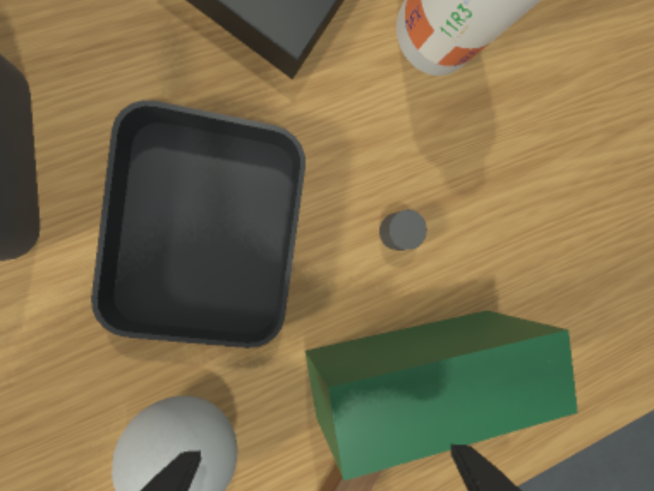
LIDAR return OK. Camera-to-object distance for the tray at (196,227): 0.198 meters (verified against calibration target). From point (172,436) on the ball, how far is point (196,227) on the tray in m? About 0.095 meters
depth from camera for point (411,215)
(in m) About 0.206 meters
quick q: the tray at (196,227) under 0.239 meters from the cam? Yep
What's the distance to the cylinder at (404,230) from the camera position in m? About 0.205 meters
